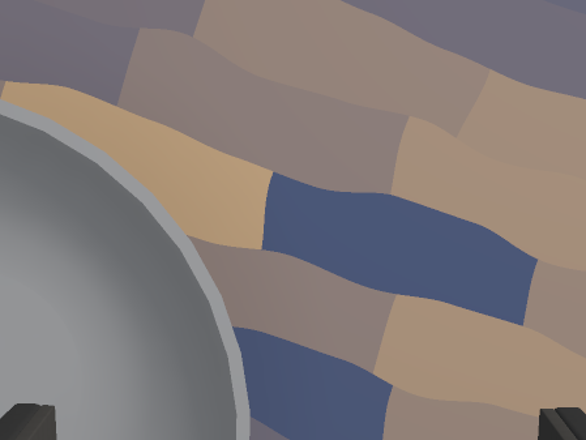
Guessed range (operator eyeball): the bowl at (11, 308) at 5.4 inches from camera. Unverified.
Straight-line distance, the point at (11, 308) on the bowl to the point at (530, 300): 5.7 inches.
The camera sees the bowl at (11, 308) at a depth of 7.3 inches.
